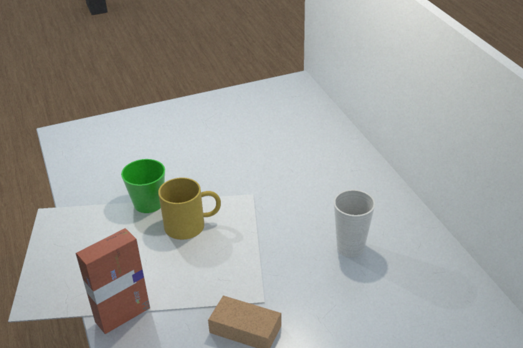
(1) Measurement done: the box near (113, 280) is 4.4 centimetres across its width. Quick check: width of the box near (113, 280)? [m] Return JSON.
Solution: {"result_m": 0.044}
